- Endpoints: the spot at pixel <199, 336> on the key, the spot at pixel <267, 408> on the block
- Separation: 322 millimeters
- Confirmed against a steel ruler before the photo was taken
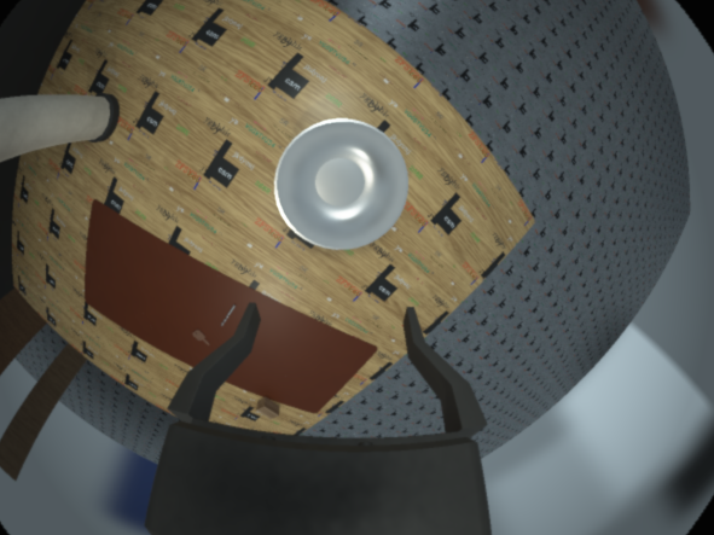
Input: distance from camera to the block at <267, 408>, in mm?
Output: 738
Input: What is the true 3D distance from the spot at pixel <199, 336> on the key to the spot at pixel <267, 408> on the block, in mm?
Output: 322
